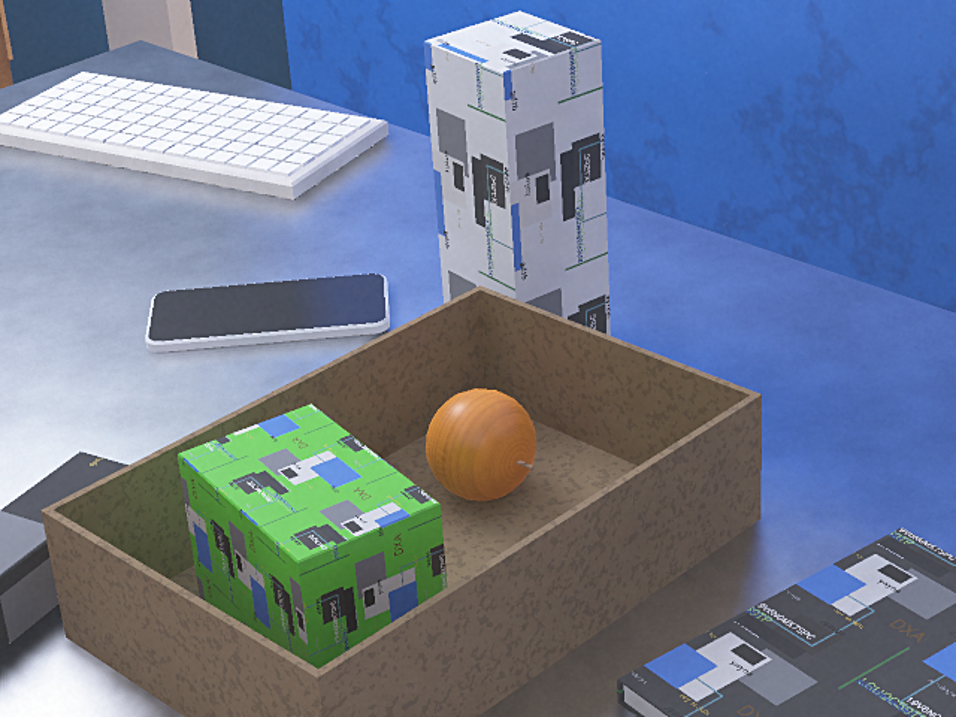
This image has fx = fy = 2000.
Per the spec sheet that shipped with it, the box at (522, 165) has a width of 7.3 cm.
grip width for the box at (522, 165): 7.3 cm
